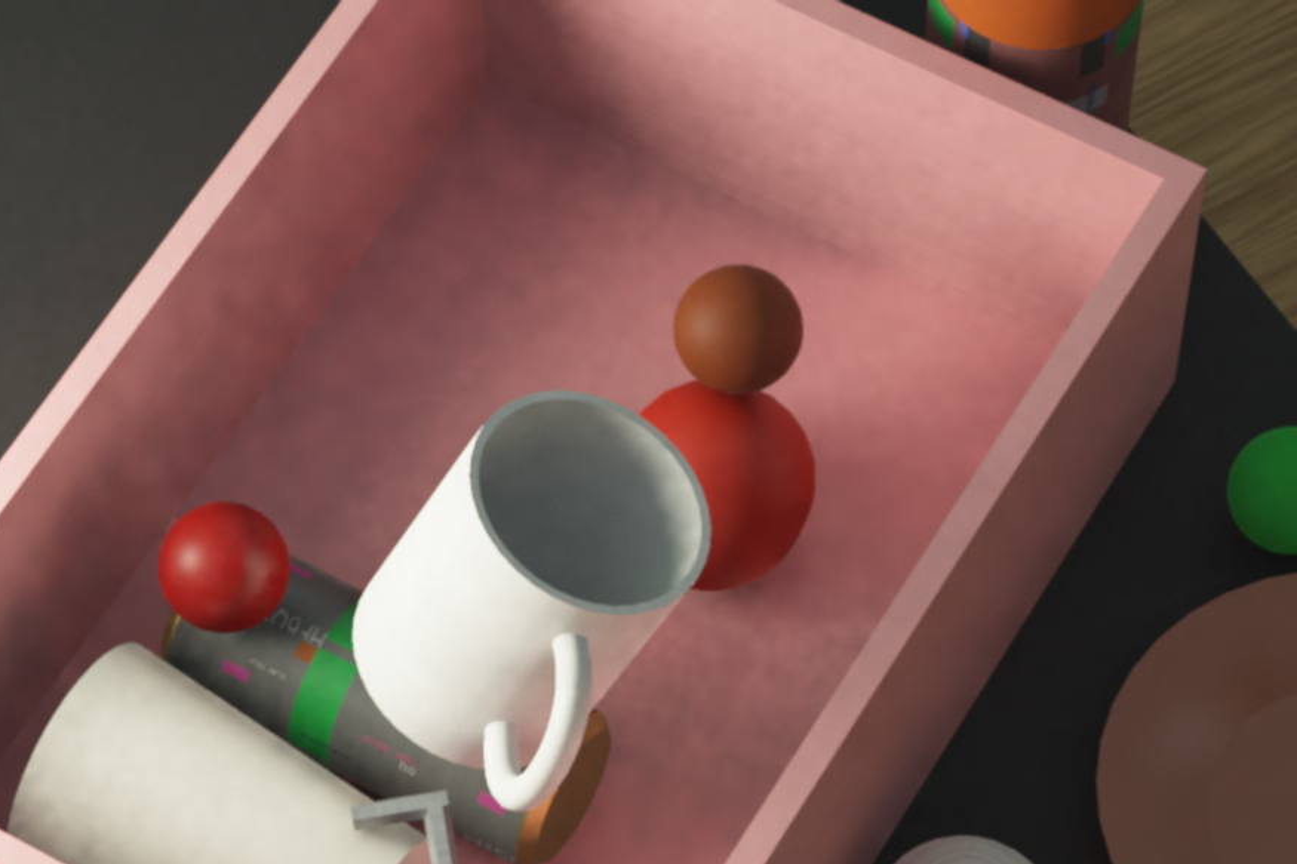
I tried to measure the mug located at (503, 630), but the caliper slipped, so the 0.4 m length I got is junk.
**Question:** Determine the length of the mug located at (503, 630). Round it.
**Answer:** about 0.1 m

